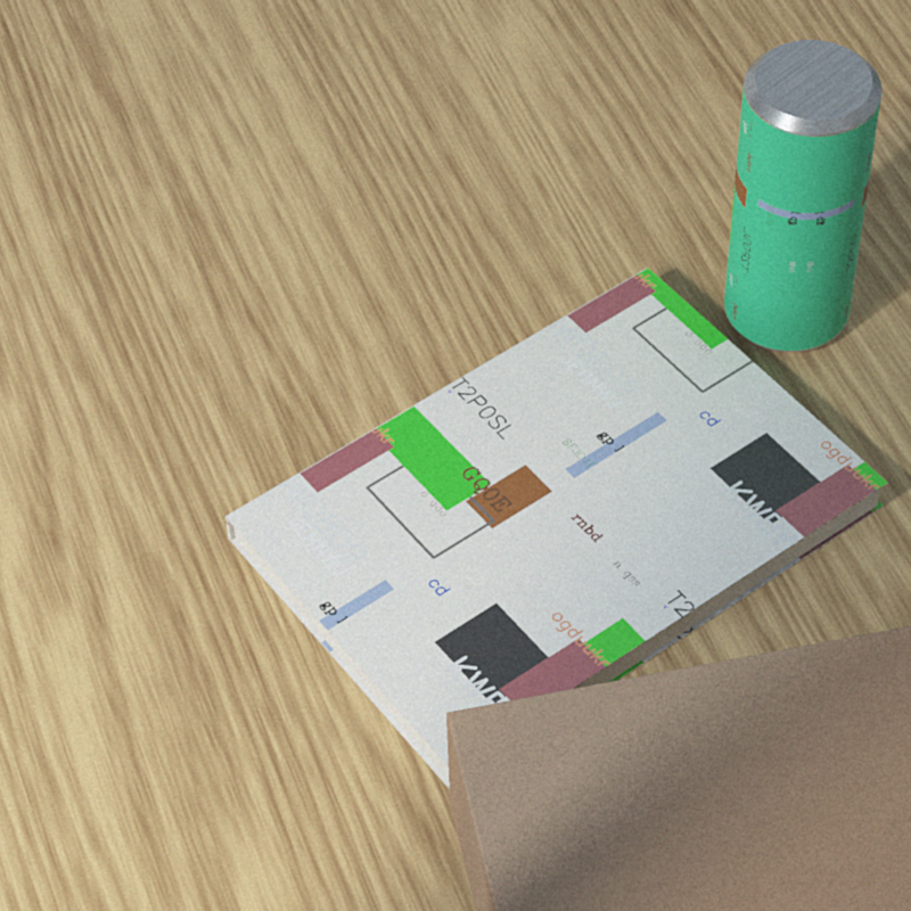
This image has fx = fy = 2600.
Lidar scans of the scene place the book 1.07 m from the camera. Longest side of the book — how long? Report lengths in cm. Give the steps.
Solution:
Depth ≈ 107.0 cm (from the question)
Endpoints: (332, 655), (769, 377)
Size in pixels = sqrt((769 - 332)^2 + (655 - 377)^2) = 518 px
True size = depth * size in pixels / focal length = 107.0 * 518 / 2600 = 21.3 cm
